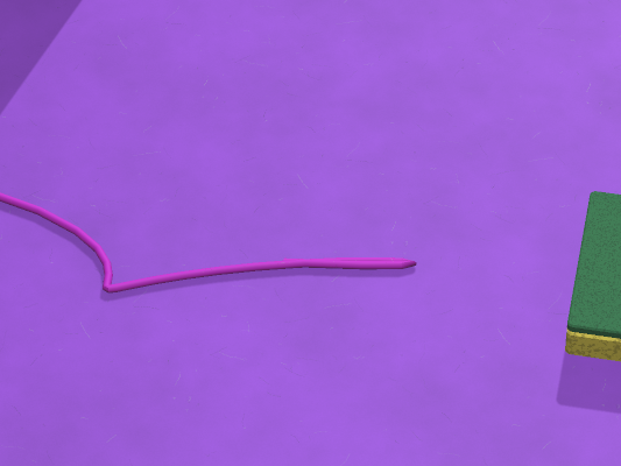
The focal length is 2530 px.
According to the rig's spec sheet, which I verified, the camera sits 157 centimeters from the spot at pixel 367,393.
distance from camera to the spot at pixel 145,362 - 159 centimeters
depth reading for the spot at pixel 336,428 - 155 centimeters
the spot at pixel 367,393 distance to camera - 157 centimeters
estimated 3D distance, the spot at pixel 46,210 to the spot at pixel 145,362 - 15 centimeters
